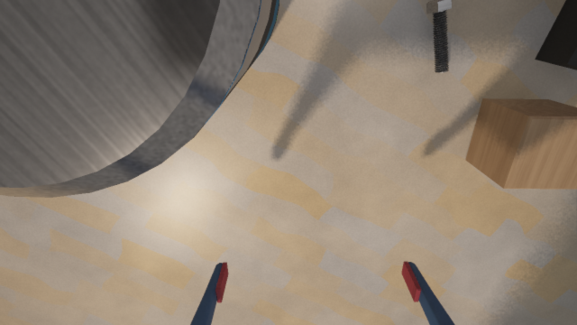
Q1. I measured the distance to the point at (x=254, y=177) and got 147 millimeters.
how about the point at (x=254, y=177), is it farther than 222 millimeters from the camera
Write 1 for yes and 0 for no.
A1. 0

